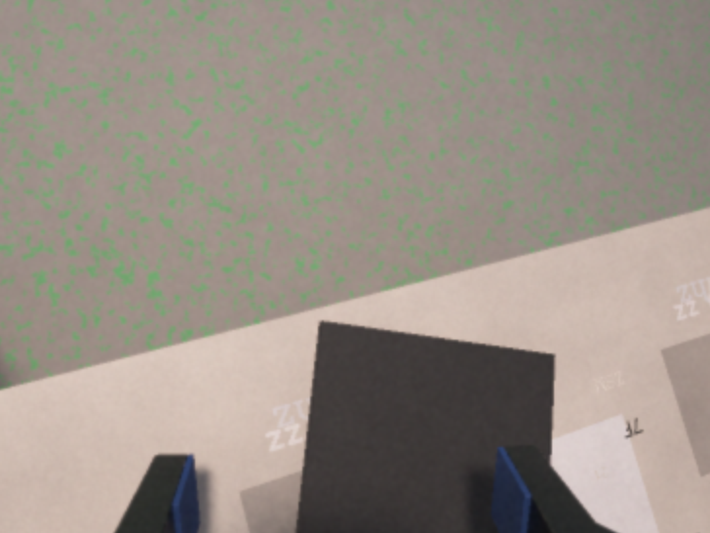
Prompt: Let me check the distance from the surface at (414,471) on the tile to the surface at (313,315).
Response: About 6.2 cm

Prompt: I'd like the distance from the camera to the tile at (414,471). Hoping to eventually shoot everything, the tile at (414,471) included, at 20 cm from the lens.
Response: About 19.1 cm

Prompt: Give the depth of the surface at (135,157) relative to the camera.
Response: About 84.9 cm

